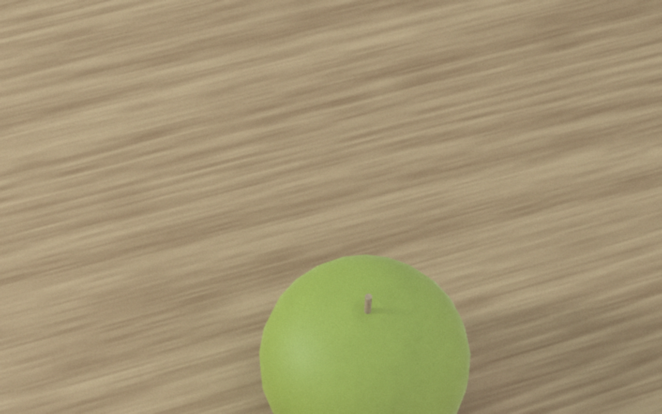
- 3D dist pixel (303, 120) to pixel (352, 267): 142 millimetres
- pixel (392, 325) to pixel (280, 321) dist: 44 millimetres
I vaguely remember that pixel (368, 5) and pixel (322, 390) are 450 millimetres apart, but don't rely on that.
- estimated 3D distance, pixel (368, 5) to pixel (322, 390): 251 millimetres
